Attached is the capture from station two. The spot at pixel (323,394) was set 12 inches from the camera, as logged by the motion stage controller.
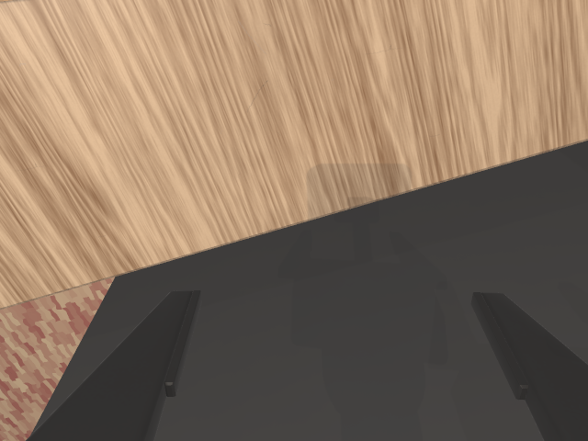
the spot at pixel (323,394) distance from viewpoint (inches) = 12
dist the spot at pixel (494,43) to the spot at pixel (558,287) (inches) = 9
